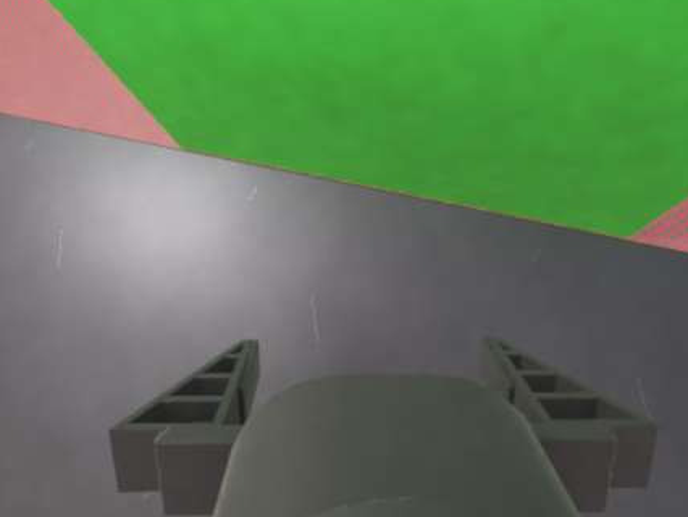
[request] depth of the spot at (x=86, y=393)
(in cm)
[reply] 41.8 centimeters.
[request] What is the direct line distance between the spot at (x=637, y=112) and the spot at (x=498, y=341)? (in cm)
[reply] 72.2 centimeters.
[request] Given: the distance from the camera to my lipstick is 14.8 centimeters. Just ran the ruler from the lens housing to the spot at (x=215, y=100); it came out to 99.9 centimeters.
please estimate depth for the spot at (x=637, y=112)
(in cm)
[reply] 69.5 centimeters.
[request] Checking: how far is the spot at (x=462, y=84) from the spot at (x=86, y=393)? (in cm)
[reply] 63.8 centimeters.
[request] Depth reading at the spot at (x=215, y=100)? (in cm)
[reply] 99.9 centimeters.
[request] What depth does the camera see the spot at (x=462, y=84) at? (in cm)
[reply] 73.5 centimeters.
